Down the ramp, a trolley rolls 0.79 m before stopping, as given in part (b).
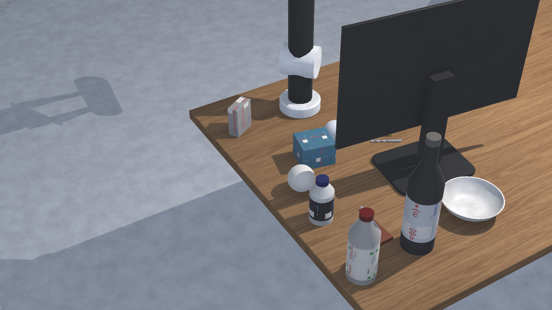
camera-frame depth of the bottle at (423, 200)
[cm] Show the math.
Actual size ≈ 7.3 cm
Edge pixels: (406, 190), (442, 196)
Size in pixels = sqrt((442 - 406)^2 + (196 - 190)^2) = 36 px
Focal length ≈ 720 px
Depth = focal length * actual size / size in pixels = 720 * 7.3 / 36 = 146.0 cm
